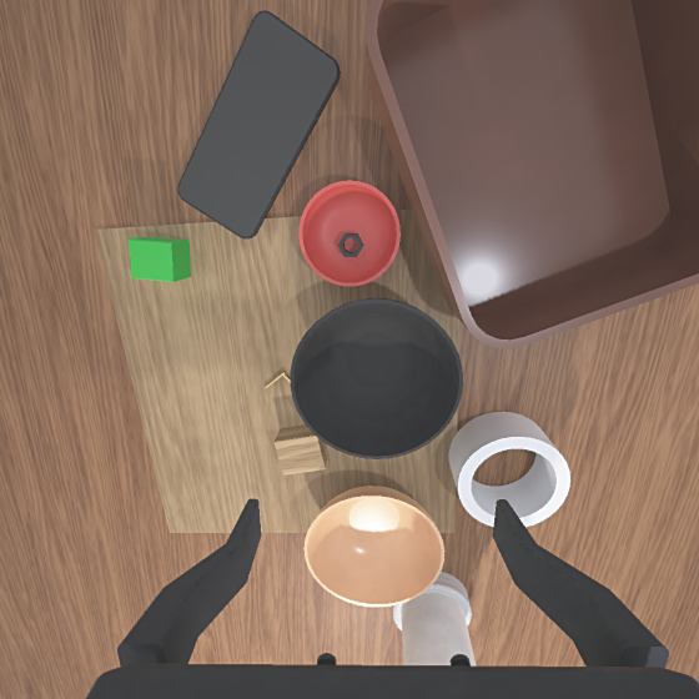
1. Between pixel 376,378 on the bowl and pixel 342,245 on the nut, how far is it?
13.1 cm.
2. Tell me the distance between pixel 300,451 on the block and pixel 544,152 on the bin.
33.7 cm.
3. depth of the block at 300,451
38.8 cm.
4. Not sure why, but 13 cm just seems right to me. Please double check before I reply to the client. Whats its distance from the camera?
38.8 cm.
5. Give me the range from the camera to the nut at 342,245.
33.6 cm.
